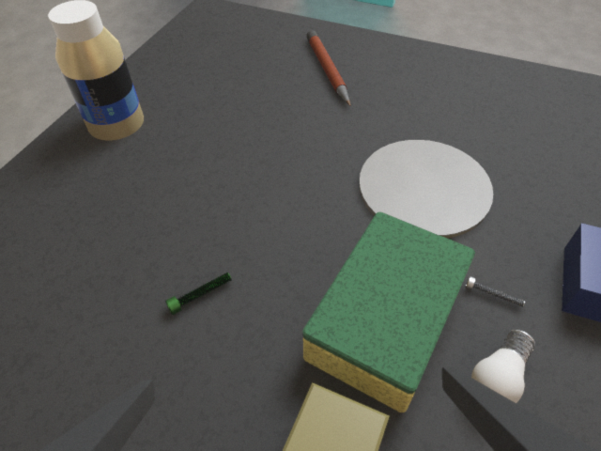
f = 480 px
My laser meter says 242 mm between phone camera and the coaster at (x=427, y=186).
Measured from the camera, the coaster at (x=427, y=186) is 242 mm away.
